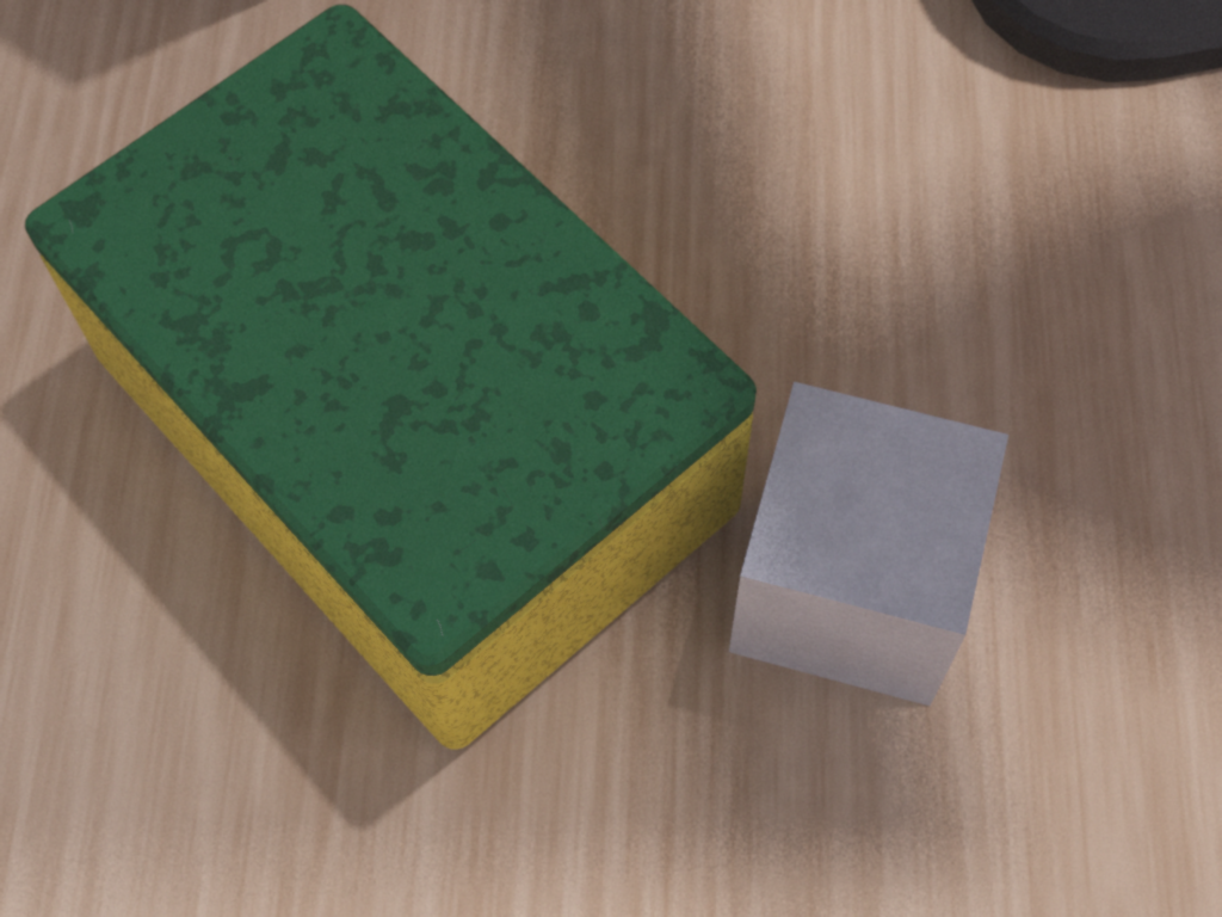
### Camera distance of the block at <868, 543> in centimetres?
approx. 23.1 centimetres

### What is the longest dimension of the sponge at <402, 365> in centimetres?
approx. 9.5 centimetres

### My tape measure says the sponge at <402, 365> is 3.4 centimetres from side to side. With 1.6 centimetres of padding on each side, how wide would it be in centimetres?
6.6 centimetres

